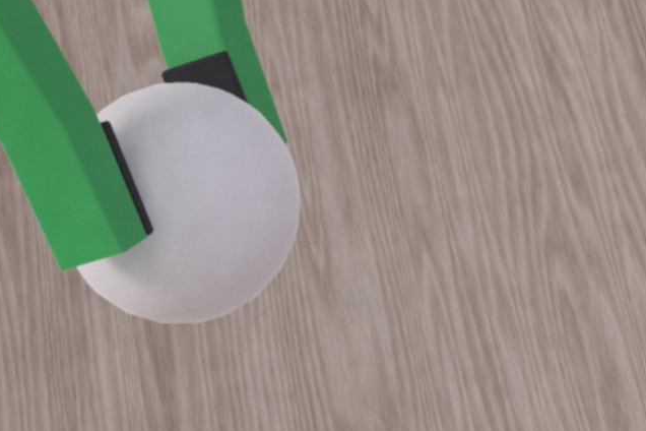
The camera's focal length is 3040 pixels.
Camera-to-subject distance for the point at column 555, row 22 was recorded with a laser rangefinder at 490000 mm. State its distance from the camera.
490000 mm can't be right. It looks like about 2283 mm.
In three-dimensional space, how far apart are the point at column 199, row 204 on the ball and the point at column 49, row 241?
26 mm.
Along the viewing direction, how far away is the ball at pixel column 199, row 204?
519 mm.
